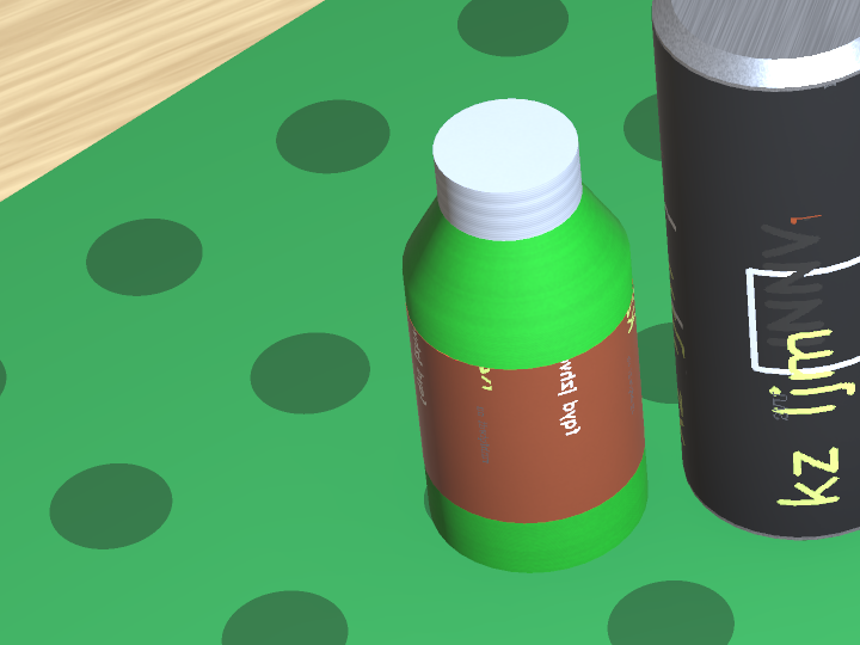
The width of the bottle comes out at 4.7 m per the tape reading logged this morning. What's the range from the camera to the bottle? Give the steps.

4.7 m can't be right, so I'll go by the picture.
Physical span: about 4.7 cm
Edge pixels: (411, 345), (636, 326)
Span in the image = sqrt((636 - 411)^2 + (345 - 326)^2) = 226 px
Focal length: about 5290 px
Distance from the camera = focal length * physical span / span in the image = 5290 * 4.7 / 226 = 110.0 cm
